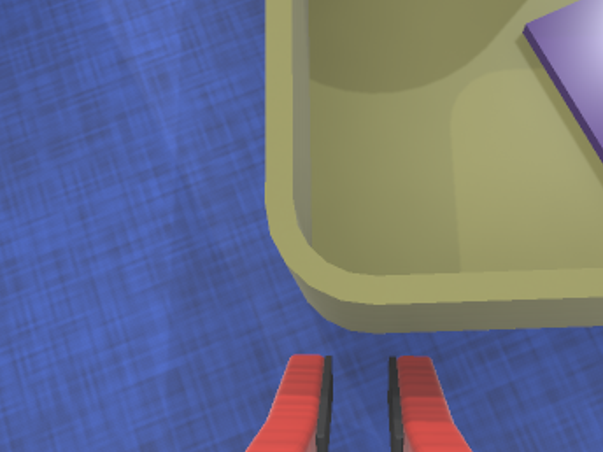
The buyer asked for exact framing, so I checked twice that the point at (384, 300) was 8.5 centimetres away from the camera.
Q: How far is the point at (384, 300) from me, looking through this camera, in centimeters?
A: 8.5 centimetres
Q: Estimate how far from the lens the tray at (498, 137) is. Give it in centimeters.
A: approx. 12.2 centimetres
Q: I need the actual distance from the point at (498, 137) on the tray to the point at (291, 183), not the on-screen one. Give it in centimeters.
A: approx. 5.2 centimetres
